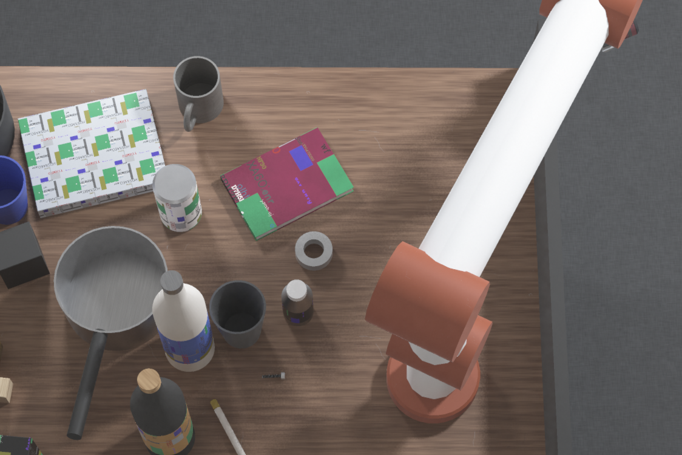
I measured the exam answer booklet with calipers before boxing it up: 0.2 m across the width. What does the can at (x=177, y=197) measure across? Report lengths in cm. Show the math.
Depth: about 257.9 cm
Opposite edges: (156, 203), (198, 192)
Apparent size = sqrt((198 - 156)^2 + (203 - 192)^2) = 43 px
Focal length: about 1710 px
True size = depth * apparent size / focal length = 257.9 * 43 / 1710 = 6.5 cm
